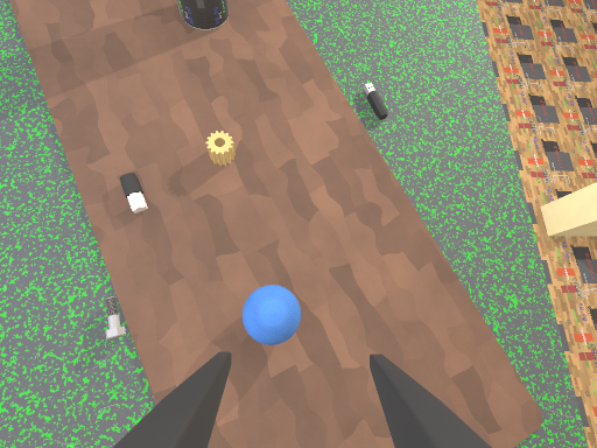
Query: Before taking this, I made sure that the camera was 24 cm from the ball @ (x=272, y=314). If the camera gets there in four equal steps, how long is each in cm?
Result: 6
